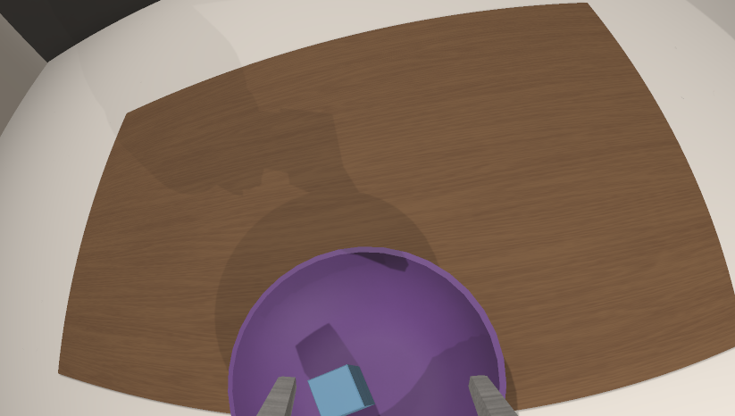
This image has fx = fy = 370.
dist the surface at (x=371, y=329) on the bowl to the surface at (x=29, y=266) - 0.48 m
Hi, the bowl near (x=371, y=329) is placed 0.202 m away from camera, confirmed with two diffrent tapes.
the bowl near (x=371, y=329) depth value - 0.202 m
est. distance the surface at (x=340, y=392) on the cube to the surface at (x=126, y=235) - 0.263 m
